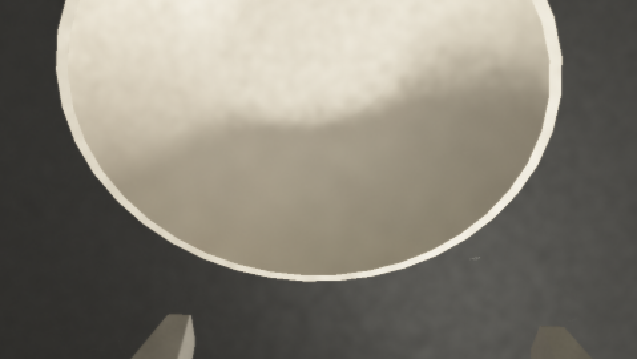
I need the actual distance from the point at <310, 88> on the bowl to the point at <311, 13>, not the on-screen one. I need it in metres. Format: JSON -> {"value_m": 0.027}
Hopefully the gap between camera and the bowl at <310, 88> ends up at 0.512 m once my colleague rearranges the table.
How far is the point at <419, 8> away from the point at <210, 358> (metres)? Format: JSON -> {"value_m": 0.212}
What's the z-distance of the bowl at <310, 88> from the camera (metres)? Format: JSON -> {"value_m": 0.205}
